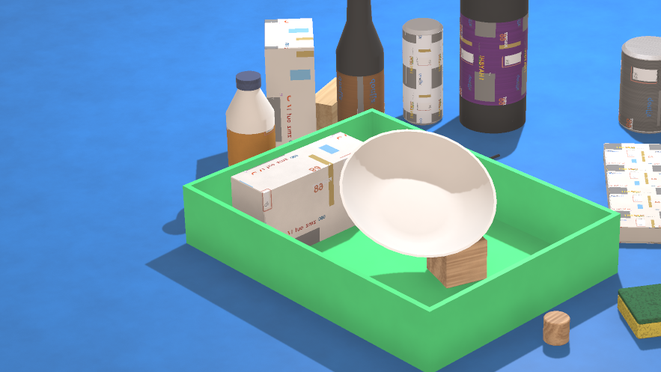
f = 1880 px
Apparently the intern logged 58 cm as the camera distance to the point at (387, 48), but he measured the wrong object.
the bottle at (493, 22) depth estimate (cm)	237
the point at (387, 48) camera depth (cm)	270
